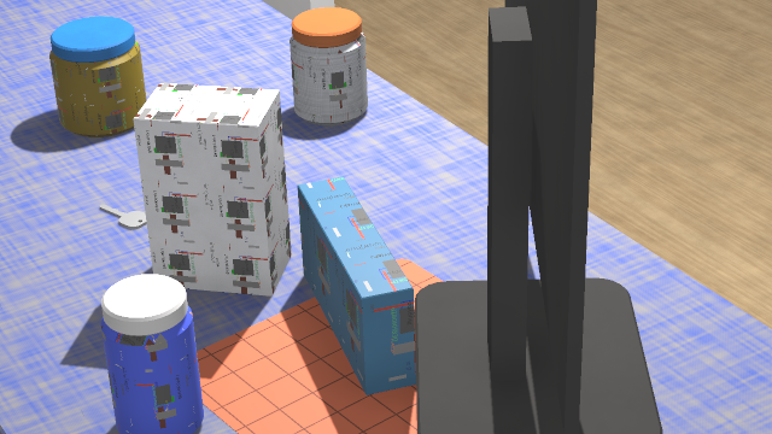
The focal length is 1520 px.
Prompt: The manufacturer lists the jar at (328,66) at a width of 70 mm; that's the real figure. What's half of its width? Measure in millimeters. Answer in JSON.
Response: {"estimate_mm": 35}

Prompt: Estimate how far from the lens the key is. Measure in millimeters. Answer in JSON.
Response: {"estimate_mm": 1332}

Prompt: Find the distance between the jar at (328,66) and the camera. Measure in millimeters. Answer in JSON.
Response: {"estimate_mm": 1433}

